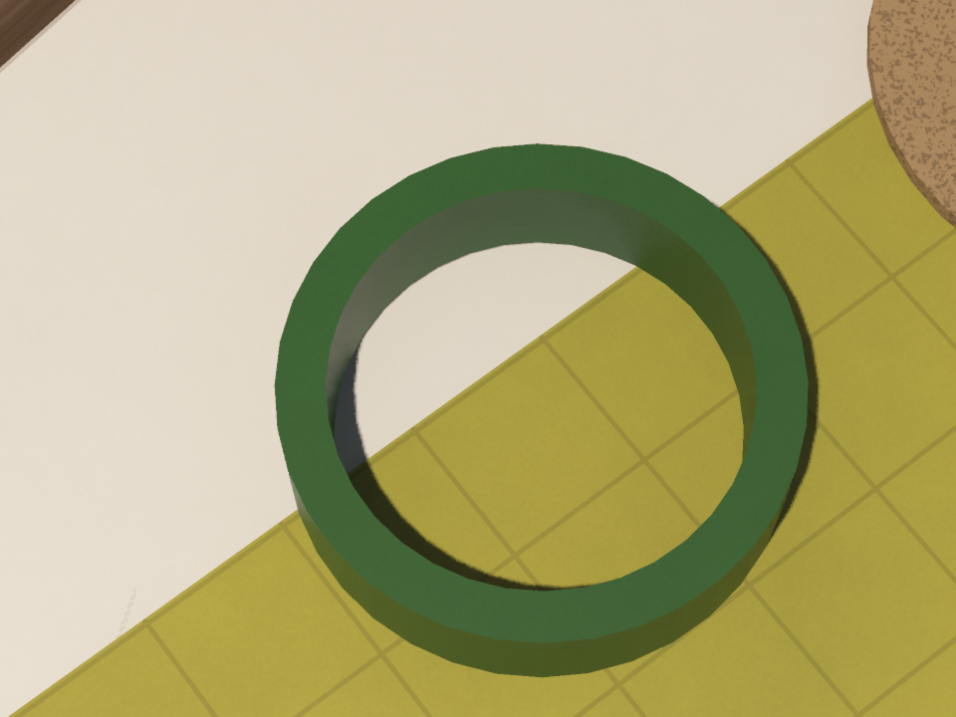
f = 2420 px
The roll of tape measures 9.3 centimeters across.
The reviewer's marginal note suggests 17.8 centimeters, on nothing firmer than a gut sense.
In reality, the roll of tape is 9.3 centimeters wide.
